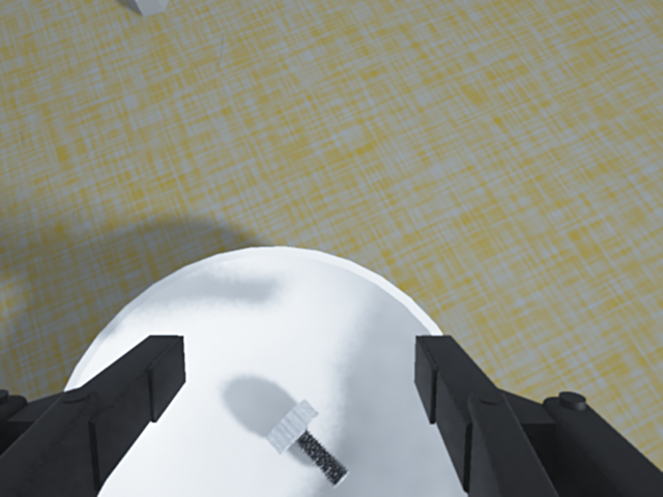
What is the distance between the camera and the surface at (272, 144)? 8.7 in
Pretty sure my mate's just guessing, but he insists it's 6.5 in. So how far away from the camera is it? 8.7 in
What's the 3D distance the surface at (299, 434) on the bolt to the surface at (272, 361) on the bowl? 1.2 in
